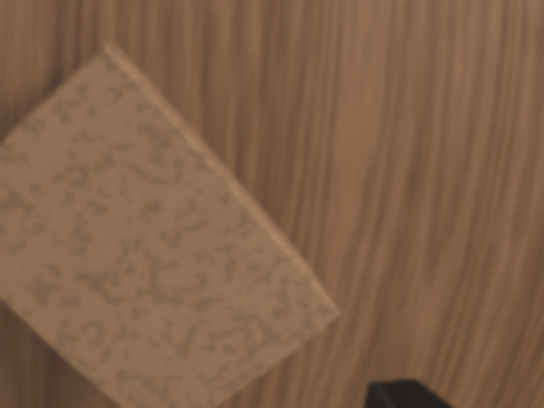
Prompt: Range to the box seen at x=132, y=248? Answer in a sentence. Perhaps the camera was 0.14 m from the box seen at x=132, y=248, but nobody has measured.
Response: It's roughly 0.11 m from the lens.

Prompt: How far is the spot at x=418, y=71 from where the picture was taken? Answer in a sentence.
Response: The depth is 0.153 m.

